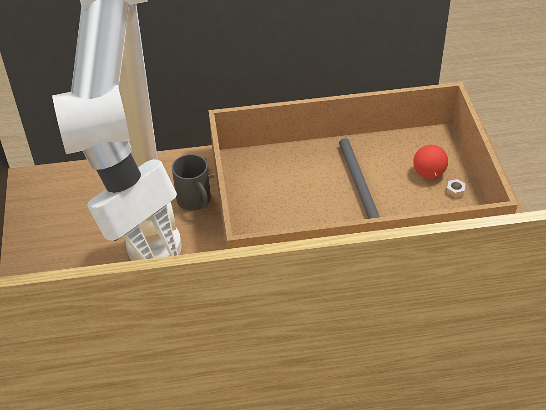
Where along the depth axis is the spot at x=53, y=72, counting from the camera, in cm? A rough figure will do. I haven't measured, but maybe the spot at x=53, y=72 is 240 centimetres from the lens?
235
